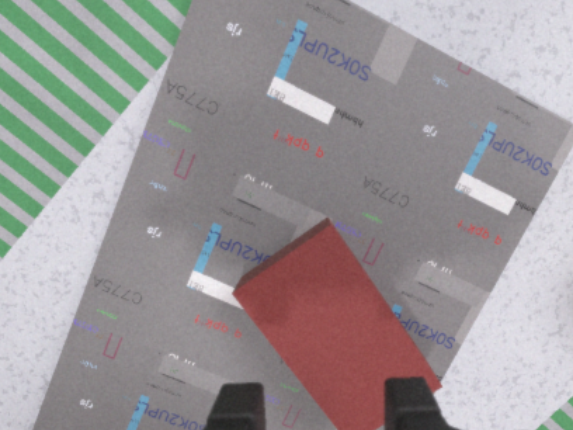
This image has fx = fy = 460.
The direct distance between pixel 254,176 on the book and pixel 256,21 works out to 5.1 cm.
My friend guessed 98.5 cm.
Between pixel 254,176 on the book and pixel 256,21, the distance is 5.1 cm.
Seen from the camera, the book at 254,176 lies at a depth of 17.5 cm.
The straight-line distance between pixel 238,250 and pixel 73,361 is 7.9 cm.
